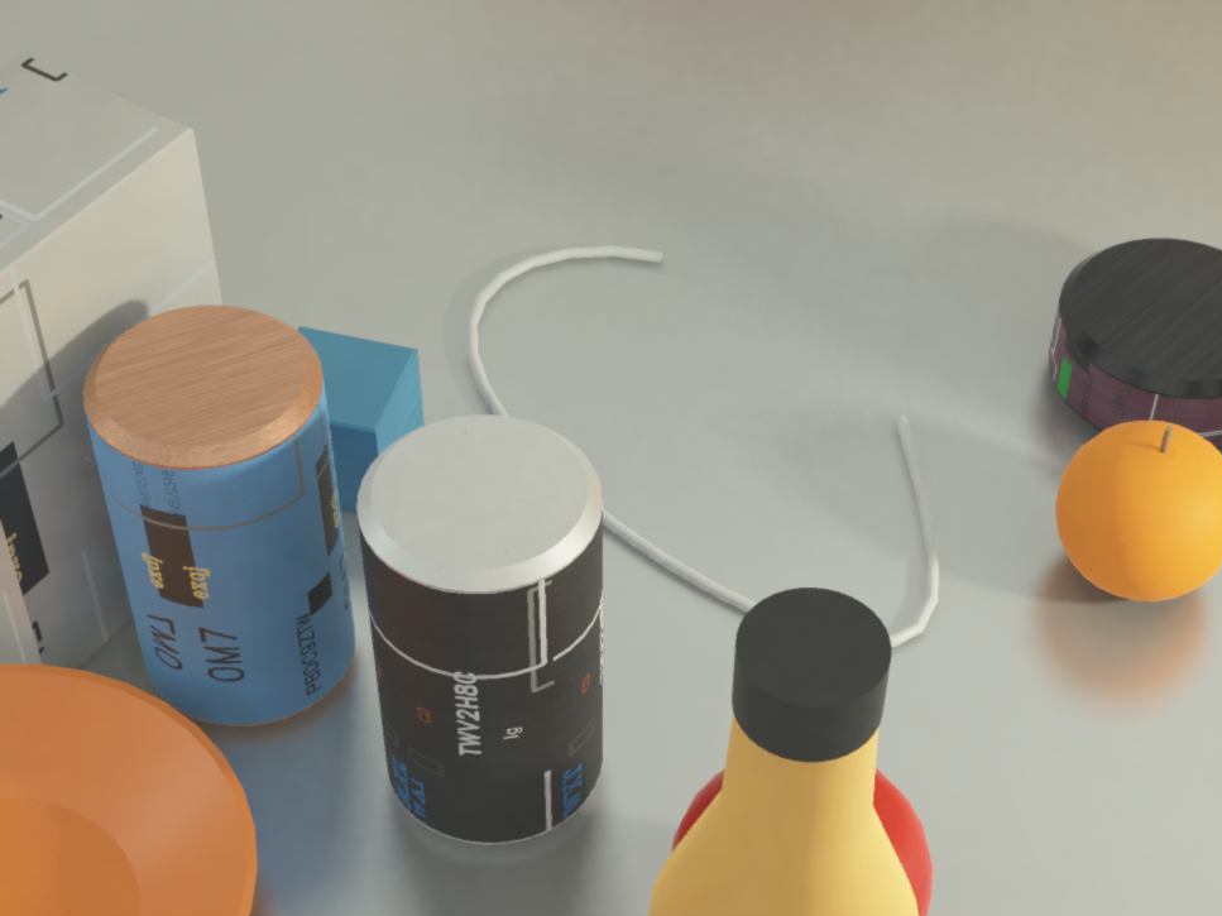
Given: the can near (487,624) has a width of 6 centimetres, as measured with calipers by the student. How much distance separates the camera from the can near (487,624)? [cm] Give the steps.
Physical size = 6.0 cm (from the question)
Edges: (370, 629), (602, 629)
Size in pixels = 602 - 370 = 232 px
Focal length ~ 2240 px
Distance from the camera = focal length * physical size / size in pixels = 2240 * 6.0 / 232 = 57.9 cm
